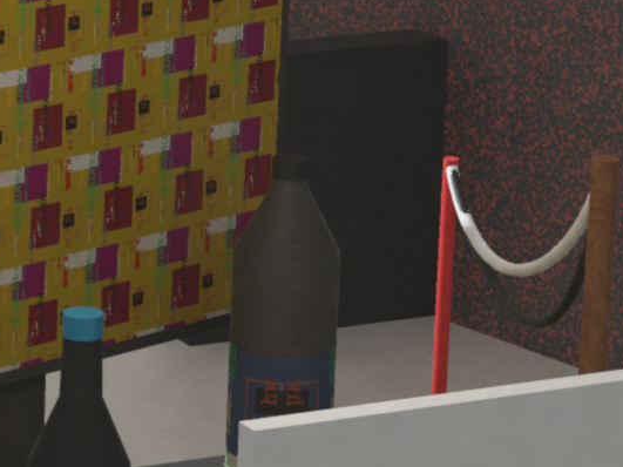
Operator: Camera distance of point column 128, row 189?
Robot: 357 cm
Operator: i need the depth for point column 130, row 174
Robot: 356 cm
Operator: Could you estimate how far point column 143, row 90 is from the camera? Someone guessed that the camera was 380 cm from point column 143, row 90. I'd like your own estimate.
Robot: 355 cm
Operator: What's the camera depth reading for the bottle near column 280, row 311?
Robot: 354 cm
